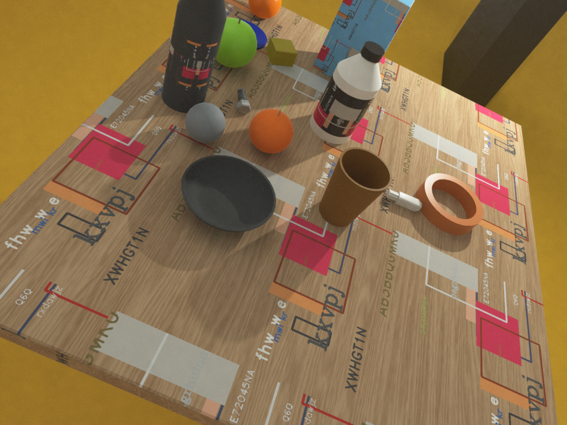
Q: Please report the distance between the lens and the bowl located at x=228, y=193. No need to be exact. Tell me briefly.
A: About 0.59 metres.
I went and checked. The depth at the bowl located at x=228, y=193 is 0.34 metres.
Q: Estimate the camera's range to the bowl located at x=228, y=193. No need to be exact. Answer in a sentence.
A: The depth is 0.34 metres.
